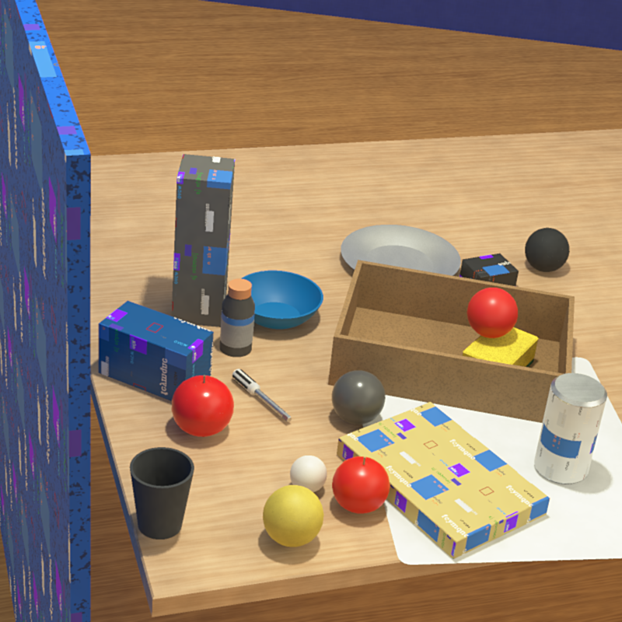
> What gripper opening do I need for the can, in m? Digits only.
0.06
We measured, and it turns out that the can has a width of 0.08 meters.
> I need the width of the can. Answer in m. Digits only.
0.08
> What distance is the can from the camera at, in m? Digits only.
1.97
